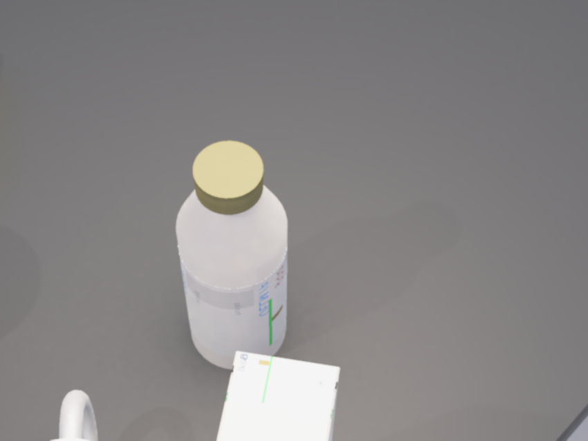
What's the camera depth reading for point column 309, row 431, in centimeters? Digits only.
39

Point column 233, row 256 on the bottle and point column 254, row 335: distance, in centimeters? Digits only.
7

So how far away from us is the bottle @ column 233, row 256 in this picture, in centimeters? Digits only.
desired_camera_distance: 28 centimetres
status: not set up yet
48

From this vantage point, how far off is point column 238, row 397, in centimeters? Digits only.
40

